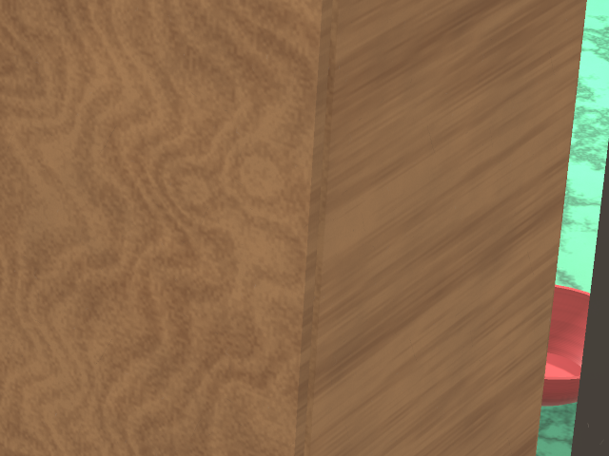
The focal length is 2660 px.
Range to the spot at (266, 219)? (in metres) 1.228 meters
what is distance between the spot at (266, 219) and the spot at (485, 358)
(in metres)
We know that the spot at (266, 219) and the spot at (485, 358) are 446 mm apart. 0.446 meters
